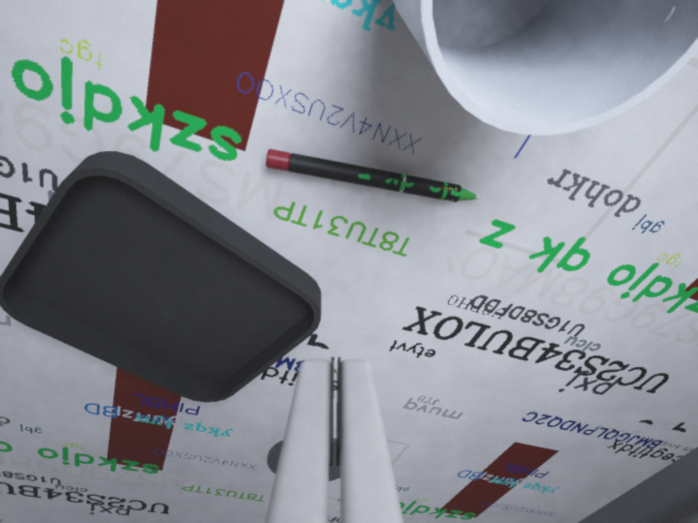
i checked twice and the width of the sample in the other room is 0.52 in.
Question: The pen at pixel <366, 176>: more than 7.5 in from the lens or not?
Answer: yes

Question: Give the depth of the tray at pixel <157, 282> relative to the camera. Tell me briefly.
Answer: Around 12.4 in.

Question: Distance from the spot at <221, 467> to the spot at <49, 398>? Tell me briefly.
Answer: About 7.1 in apart.

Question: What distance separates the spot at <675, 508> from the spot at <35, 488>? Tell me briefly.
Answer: I get 29.8 in.

